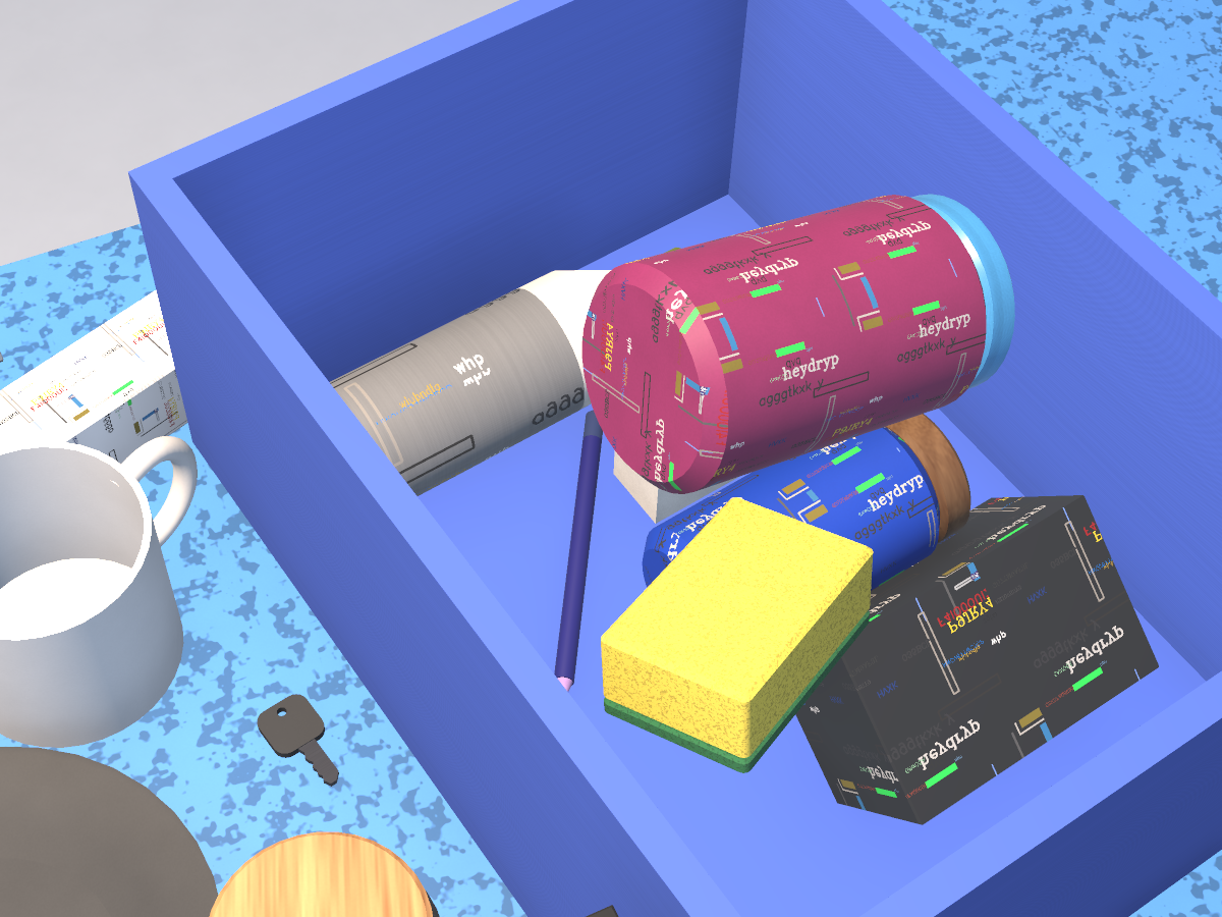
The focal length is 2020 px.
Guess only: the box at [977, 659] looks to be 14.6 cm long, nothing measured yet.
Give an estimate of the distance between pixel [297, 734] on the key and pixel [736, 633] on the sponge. Roughly 23.5 cm.
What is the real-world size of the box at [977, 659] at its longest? Roughly 13.7 cm.
